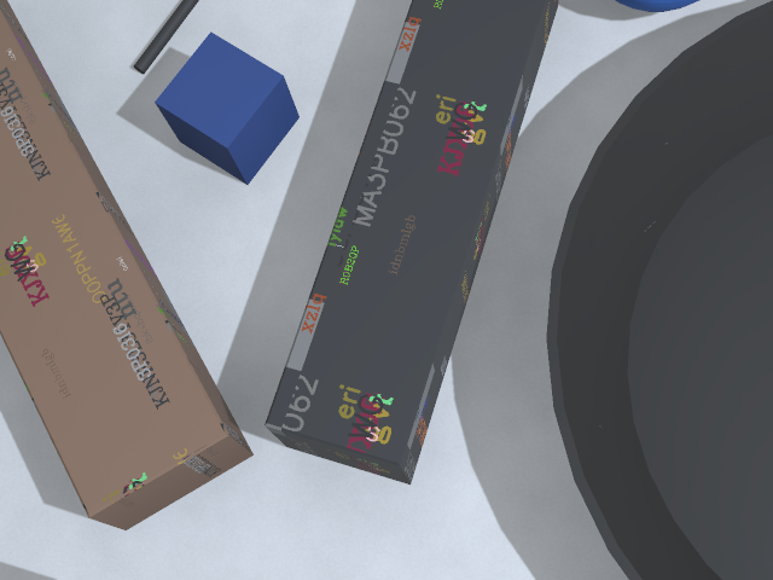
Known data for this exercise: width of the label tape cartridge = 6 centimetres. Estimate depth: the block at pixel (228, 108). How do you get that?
True size ≈ 4.3 cm
Opposite edges: (182, 70), (278, 144)
Apparent size = sqrt((278 - 182)^2 + (144 - 70)^2) = 121 px
Focal length ≈ 1160 px
Distance from the camera = focal length * true size / apparent size = 1160 * 4.3 / 121 = 41.2 cm
